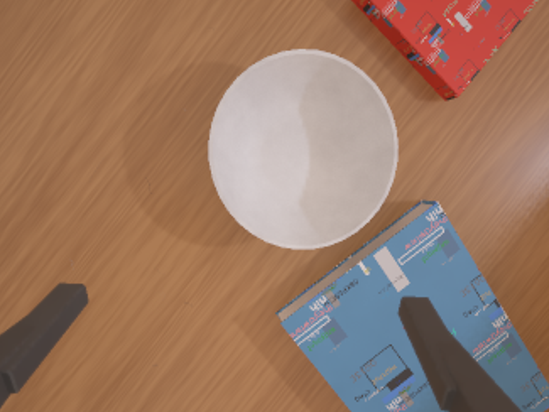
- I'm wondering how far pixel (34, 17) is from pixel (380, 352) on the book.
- 38.3 centimetres
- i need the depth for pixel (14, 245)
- 30.7 centimetres
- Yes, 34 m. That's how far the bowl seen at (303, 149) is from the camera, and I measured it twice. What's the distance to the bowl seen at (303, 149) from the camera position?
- I think there's been a mix-up: it looks like 33.5 centimetres, not 34 m.
